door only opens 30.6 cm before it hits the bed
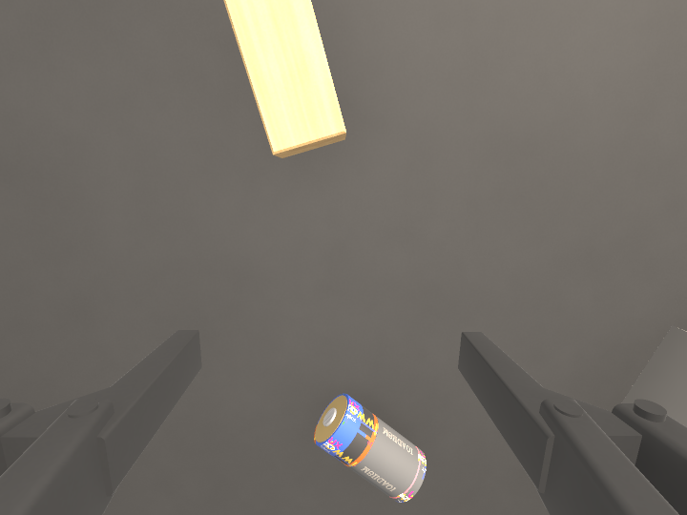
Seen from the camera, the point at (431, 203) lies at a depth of 15.5 cm.
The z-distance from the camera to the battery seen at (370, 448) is 15.5 cm.
